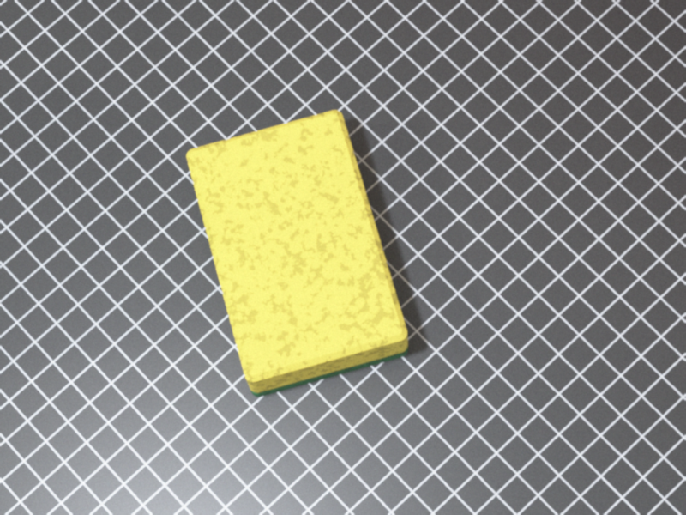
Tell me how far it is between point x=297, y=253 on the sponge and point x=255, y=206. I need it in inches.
About 1 inch
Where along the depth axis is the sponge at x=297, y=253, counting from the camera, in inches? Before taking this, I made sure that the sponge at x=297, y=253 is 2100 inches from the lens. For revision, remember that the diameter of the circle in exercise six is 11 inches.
Roughly 26.2 inches. The 2100 inches figure must have the wrong number or unit.
